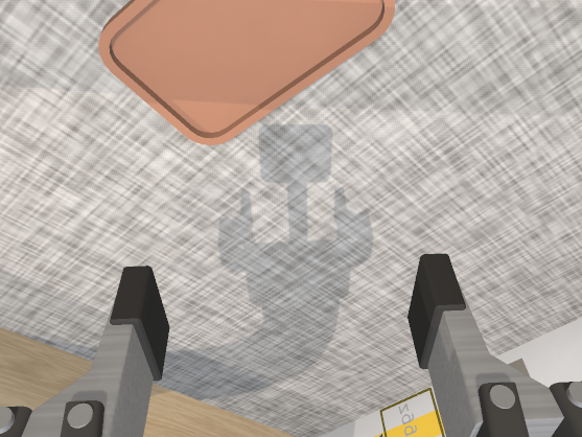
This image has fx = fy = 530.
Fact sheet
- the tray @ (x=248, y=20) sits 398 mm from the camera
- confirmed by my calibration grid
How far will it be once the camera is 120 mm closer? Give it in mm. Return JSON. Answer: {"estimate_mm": 278}
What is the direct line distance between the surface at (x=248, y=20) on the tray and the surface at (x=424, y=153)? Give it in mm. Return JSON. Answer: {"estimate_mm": 217}
